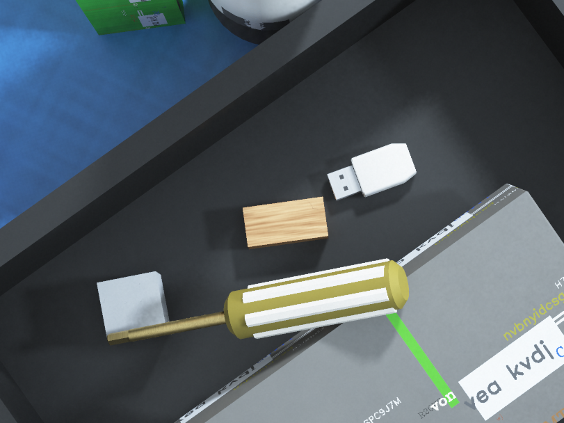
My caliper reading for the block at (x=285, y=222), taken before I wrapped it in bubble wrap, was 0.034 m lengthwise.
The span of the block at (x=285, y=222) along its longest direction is 0.034 m.
